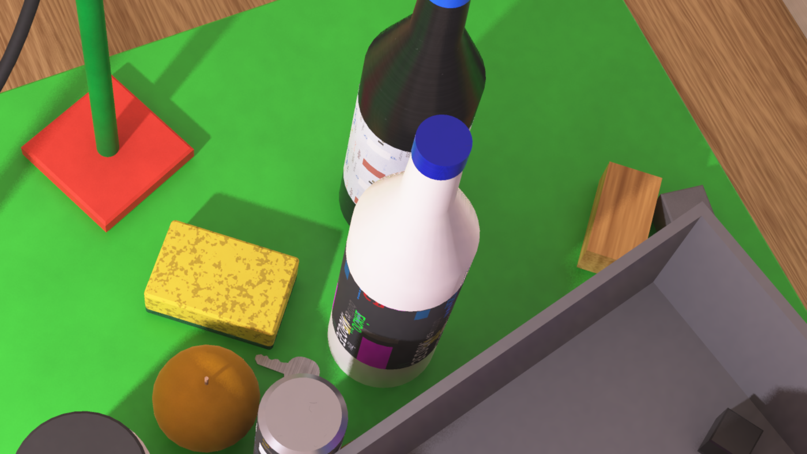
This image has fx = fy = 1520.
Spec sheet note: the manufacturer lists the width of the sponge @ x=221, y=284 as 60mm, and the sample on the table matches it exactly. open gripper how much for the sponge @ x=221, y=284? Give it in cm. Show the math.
True span ≈ 6.0 cm, as given
There's nothing to calculate: the width is 6.0 cm.
